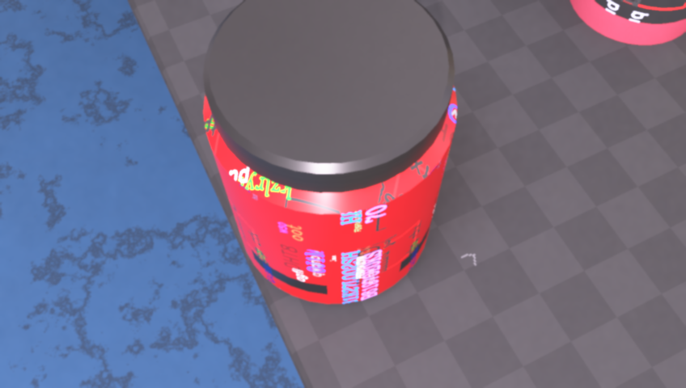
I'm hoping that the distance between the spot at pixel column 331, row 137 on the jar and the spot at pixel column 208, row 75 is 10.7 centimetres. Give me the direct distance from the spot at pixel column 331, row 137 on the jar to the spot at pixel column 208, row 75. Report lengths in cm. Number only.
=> 4.2
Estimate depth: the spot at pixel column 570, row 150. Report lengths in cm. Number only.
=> 30.8
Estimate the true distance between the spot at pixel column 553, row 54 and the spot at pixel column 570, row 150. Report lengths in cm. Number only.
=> 5.5
